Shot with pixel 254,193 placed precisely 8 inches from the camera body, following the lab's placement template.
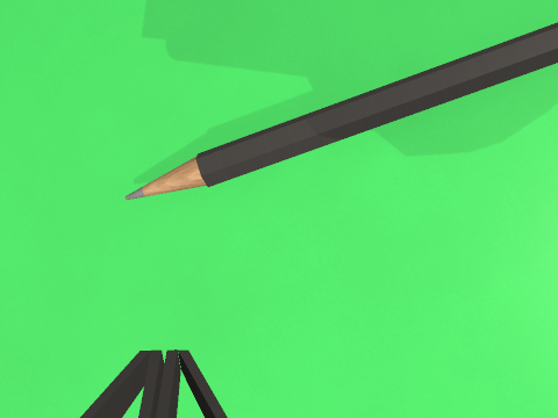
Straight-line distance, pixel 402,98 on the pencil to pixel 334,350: 3 inches.
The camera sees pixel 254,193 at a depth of 8 inches.
